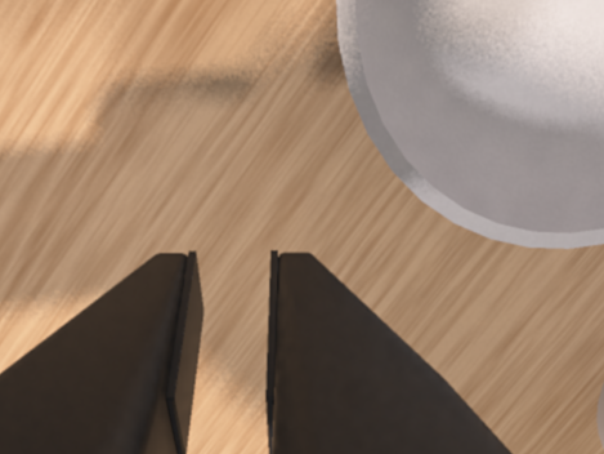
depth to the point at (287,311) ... 91 millimeters
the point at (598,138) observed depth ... 140 millimeters
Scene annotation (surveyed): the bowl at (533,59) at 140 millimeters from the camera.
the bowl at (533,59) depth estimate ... 140 millimeters
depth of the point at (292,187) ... 145 millimeters
